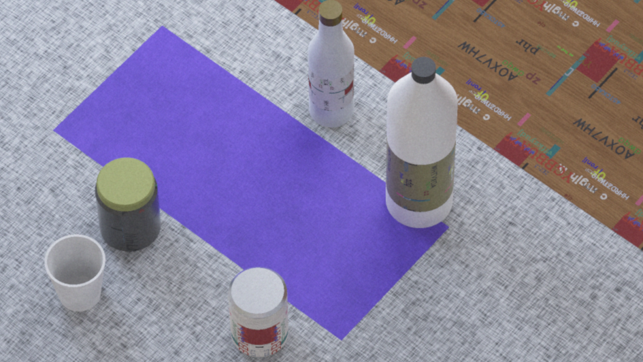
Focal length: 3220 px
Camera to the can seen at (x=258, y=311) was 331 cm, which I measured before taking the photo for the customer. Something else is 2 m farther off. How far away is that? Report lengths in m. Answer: 5.31
